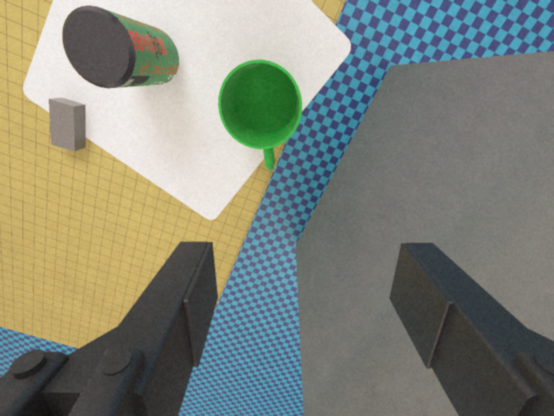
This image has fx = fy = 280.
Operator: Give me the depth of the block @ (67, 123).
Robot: 14.8 inches
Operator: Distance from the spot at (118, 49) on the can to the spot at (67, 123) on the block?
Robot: 7.6 inches
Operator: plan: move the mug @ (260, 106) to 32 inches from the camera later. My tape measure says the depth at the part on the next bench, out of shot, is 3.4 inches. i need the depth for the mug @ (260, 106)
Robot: 14.8 inches
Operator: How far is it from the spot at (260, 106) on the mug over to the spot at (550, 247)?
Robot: 15.1 inches
